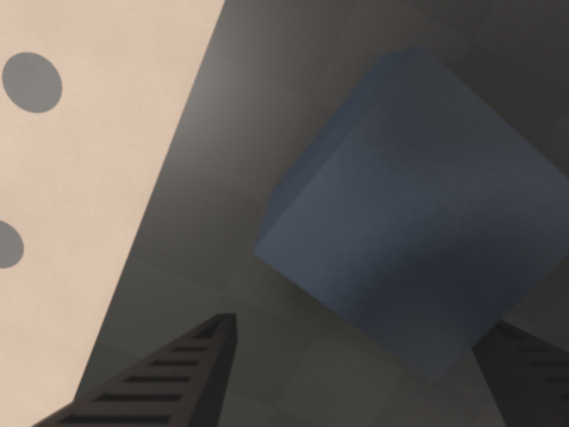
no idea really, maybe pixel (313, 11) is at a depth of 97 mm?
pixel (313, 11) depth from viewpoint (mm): 128
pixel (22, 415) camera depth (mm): 177
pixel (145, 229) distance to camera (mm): 150
